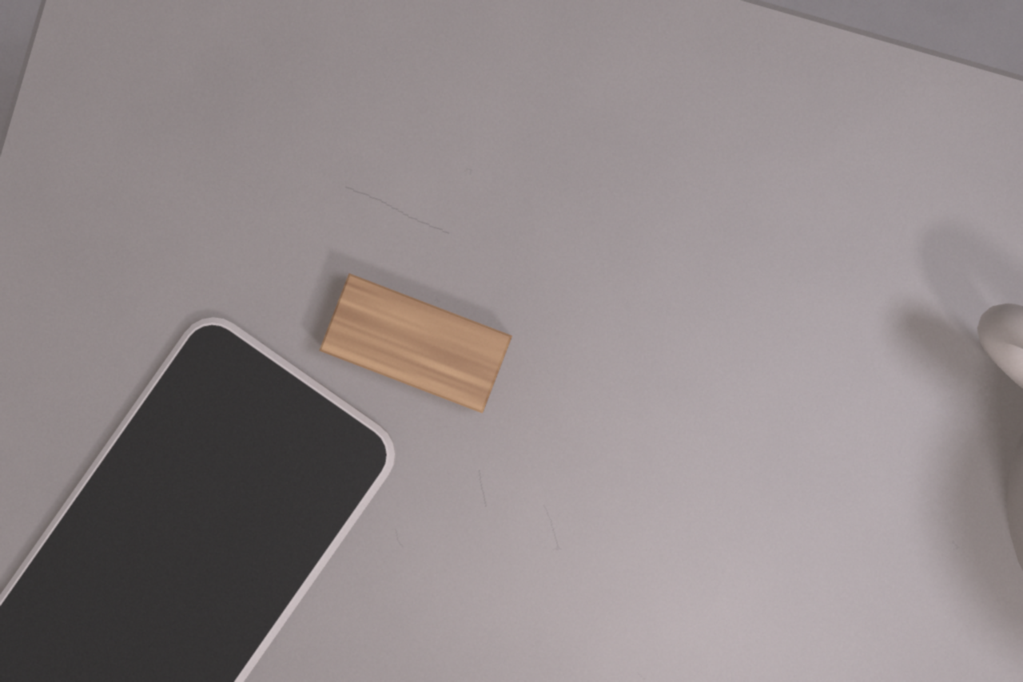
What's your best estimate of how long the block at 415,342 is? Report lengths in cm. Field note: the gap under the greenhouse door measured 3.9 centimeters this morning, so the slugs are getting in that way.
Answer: 4.6
